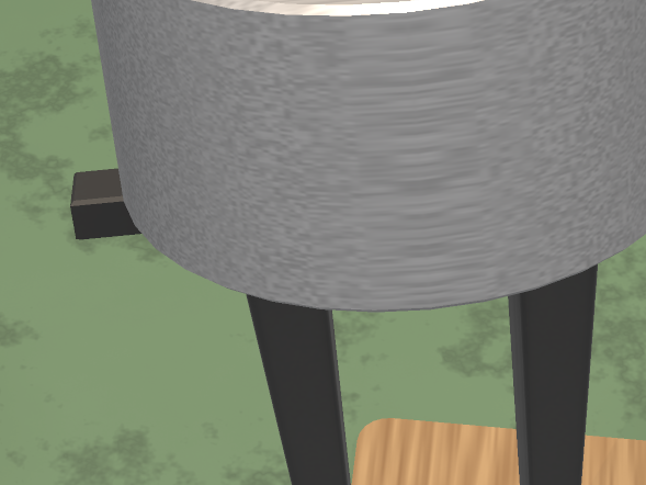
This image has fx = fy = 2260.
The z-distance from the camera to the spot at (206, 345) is 84 centimeters.
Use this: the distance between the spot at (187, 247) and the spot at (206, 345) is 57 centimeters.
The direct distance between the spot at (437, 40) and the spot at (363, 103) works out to 1 centimeter.
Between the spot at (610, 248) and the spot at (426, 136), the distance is 3 centimeters.
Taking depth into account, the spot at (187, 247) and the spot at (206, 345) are 57 centimeters apart.
